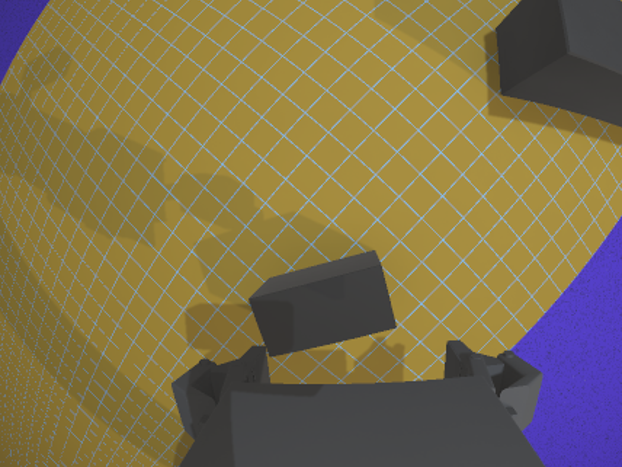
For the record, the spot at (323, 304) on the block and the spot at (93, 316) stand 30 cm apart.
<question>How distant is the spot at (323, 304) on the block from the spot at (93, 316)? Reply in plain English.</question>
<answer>It comes to 30 cm.</answer>
